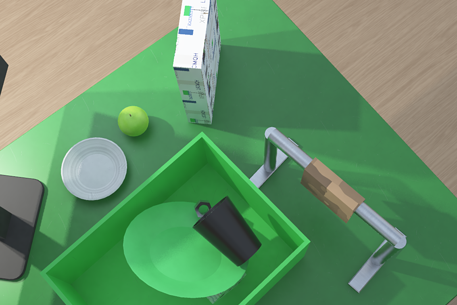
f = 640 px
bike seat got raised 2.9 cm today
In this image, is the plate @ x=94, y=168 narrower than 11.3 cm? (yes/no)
No
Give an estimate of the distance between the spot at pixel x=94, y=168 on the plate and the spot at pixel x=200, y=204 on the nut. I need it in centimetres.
28 cm
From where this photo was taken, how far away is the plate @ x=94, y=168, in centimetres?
140.4 cm
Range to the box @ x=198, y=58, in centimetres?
117.8 cm
